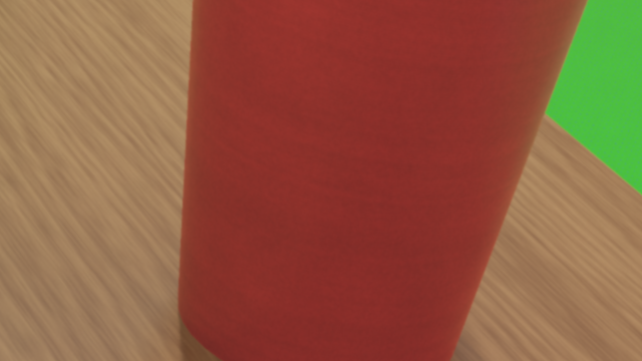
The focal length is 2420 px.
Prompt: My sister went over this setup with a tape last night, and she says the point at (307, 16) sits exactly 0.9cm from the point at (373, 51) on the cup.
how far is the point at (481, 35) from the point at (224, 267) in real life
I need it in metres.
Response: A string stretched from the point at (224, 267) to the point at (481, 35) would measure 0.049 m.

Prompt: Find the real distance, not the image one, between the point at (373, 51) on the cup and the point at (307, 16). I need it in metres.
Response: The distance from the point at (373, 51) on the cup to the point at (307, 16) is 0.009 m.

